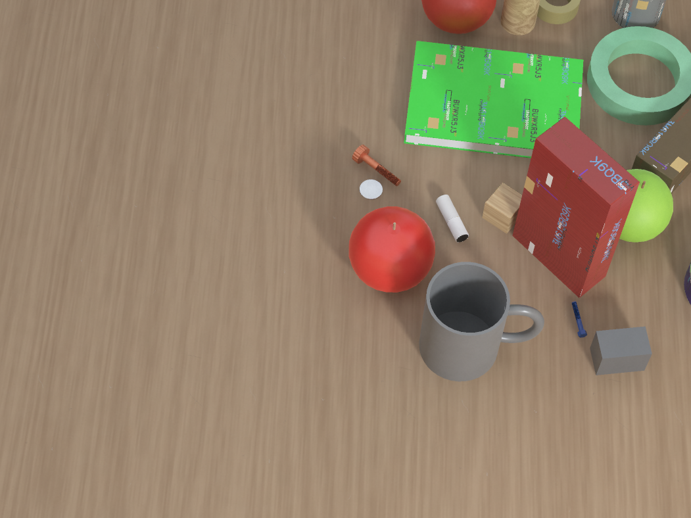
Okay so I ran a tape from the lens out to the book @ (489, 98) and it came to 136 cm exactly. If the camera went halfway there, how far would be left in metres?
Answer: 0.68 m.
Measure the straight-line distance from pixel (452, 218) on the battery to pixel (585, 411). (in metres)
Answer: 0.2 m.
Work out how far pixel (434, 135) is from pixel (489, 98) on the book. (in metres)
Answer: 0.07 m.
